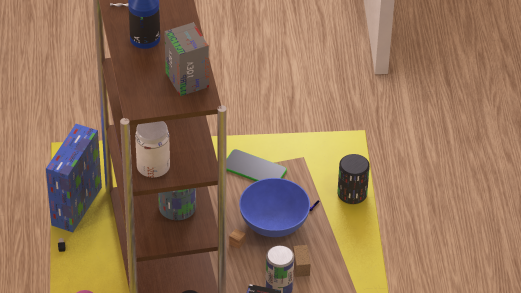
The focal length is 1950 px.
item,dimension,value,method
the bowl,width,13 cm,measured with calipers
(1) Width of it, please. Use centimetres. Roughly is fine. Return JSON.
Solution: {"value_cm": 13}
